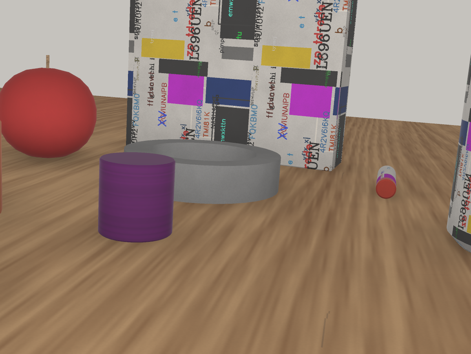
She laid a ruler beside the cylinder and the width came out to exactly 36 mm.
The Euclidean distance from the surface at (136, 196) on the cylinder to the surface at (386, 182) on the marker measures 200 mm.
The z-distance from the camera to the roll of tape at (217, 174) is 366 mm.
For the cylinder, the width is 36 mm.
